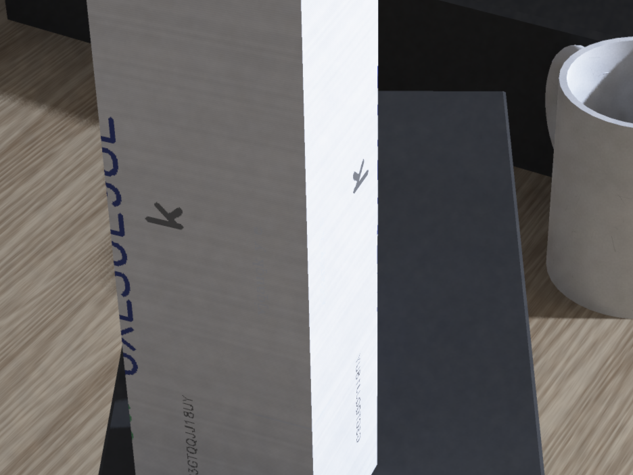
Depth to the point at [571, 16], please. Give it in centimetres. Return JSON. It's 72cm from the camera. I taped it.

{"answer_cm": 72}

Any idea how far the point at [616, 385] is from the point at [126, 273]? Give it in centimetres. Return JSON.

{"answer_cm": 27.5}

